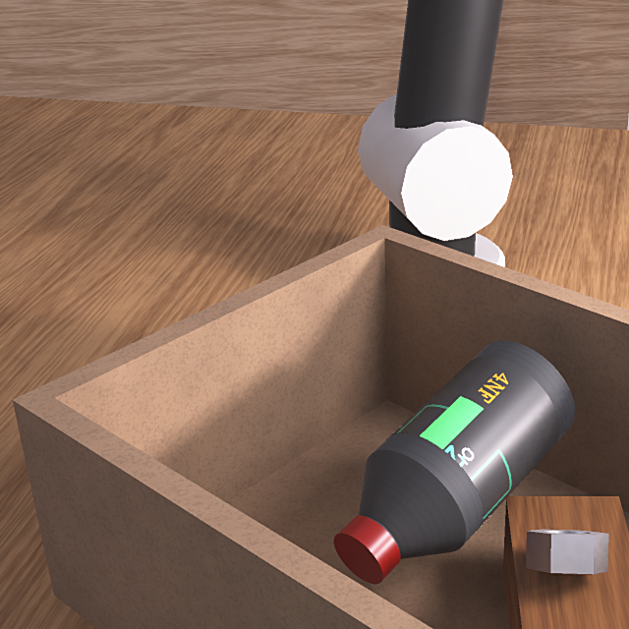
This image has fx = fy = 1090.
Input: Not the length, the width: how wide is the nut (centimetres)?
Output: I'd estimate 1.9 centimeters.
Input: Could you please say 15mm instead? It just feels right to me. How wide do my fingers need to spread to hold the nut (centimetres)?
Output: My estimate is 1.9 centimeters.
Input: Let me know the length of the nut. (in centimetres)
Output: I make the nut about 3.6 centimeters.
